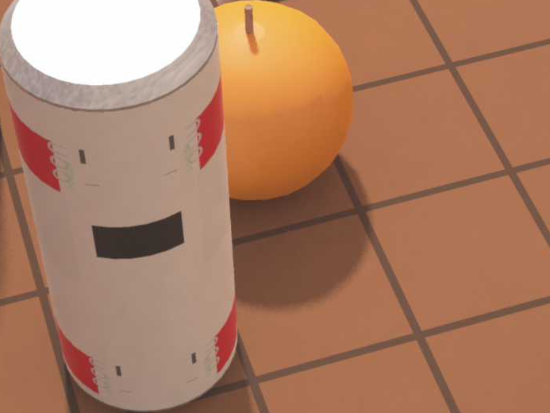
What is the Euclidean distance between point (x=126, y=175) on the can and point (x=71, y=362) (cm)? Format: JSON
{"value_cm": 10}

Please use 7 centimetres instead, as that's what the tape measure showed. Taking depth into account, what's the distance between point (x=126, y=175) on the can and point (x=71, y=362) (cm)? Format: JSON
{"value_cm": 7}

